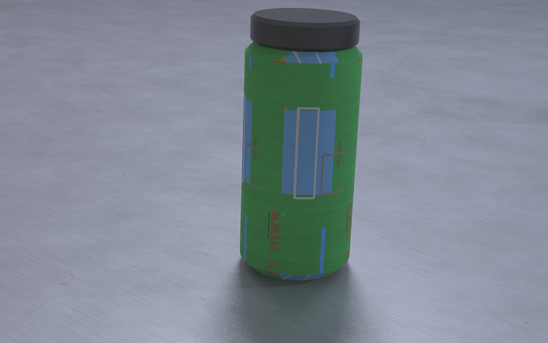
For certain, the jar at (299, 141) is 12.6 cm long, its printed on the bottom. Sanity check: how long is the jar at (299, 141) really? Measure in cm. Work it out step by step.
Physical size = 12.6 cm (as stated)
There's nothing to calculate: the length is 12.6 cm.
